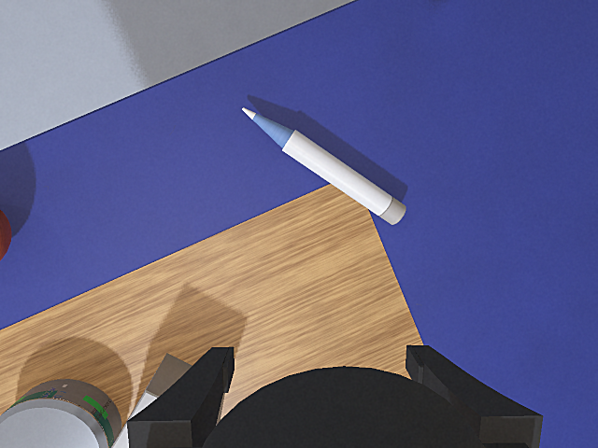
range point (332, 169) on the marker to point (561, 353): 0.271 meters
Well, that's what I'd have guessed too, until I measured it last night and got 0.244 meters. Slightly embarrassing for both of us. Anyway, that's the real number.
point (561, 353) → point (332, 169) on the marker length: 0.244 meters
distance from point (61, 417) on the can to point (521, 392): 0.34 meters
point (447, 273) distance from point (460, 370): 0.188 meters
